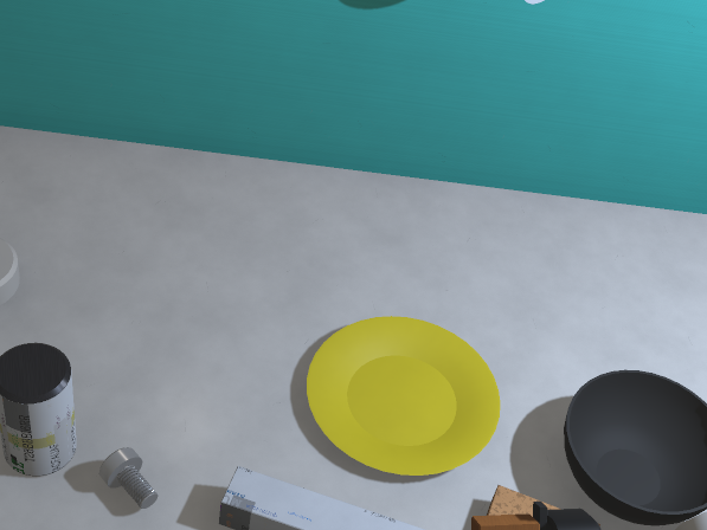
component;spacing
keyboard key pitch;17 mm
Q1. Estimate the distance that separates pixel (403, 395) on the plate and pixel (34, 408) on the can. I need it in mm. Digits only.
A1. 378

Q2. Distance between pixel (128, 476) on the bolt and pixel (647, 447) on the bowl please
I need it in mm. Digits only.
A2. 525

